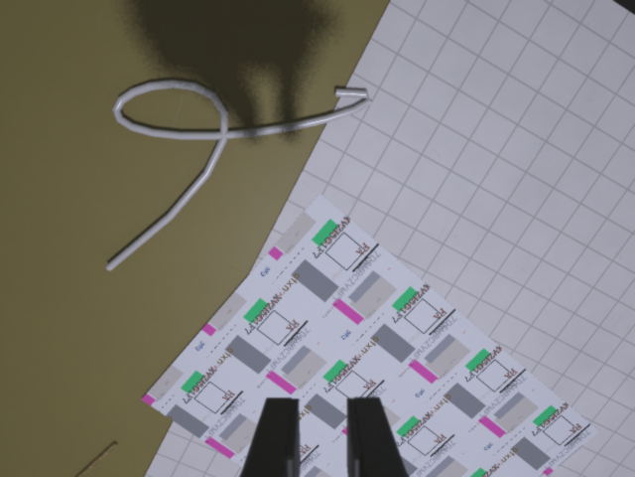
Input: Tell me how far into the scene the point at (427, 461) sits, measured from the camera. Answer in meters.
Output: 0.36 m
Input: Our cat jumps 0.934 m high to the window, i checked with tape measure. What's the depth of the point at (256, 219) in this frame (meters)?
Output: 0.307 m
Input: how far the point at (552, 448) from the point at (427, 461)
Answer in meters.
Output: 0.102 m
